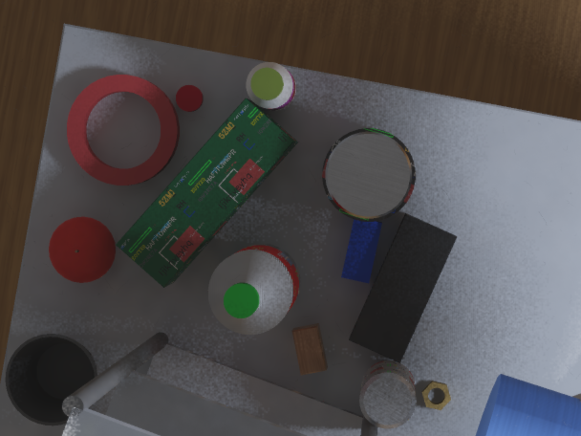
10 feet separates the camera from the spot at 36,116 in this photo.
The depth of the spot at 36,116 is 10 feet.
